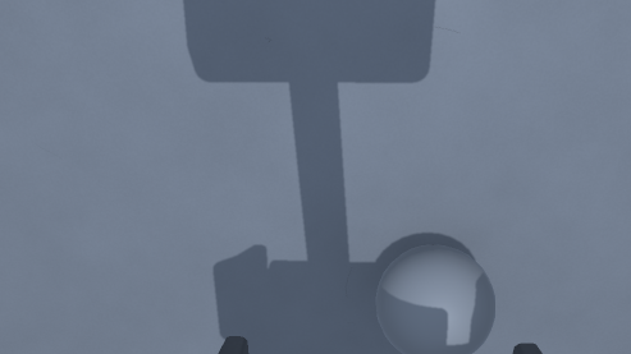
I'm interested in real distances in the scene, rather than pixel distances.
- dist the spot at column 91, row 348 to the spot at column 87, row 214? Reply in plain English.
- Roughly 6.3cm in a straight line.
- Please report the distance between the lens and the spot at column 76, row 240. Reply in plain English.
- 20cm or so.
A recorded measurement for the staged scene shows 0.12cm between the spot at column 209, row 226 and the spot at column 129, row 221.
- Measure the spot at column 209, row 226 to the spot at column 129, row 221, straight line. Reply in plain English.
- About 2.8cm, going by the photo. Is 0.12cm a typo?
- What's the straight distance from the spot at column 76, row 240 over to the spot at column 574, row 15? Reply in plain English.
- ~18.3cm
